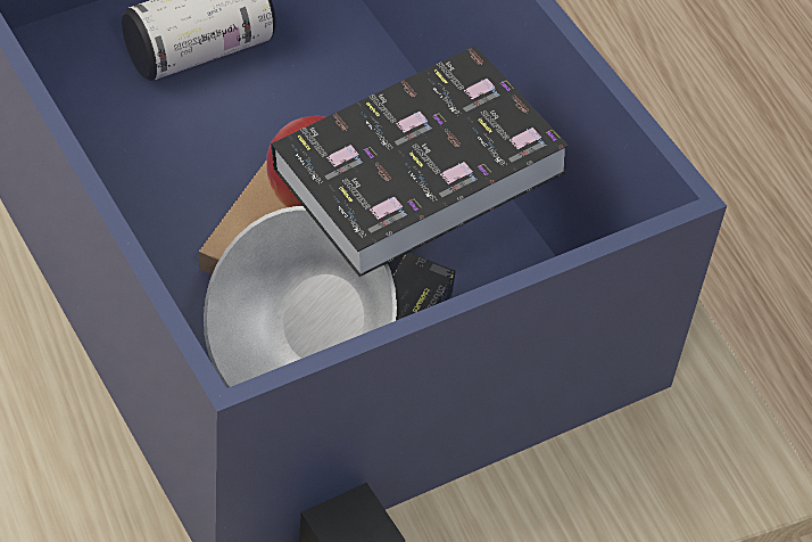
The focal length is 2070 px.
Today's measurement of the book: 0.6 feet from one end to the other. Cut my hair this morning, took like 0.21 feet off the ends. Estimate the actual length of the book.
The longest visible dimension of the book is 0.6 feet.
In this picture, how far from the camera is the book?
Relative to the camera, the book sits at a depth of 4.9 feet.
